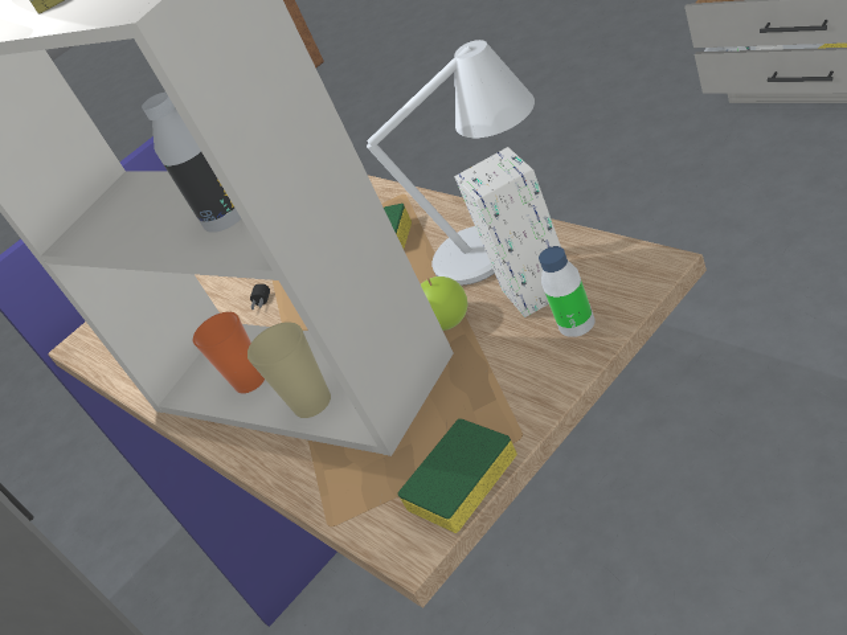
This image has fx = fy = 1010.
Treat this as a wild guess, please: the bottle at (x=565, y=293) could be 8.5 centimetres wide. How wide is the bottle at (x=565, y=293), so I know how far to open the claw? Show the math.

Depth ≈ 114.0 cm
Opposite edges: (547, 298), (582, 284)
Size in pixels = sqrt((582 - 547)^2 + (298 - 284)^2) = 38 px
Real size = depth * size in pixels / focal length = 114.0 * 38 / 1010 = 4.3 cm
